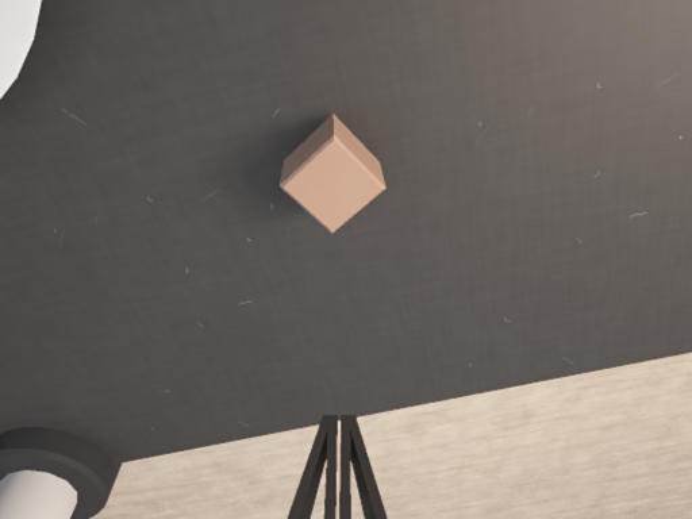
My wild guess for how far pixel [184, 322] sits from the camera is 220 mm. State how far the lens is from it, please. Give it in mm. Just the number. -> 289
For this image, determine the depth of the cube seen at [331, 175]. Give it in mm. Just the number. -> 207
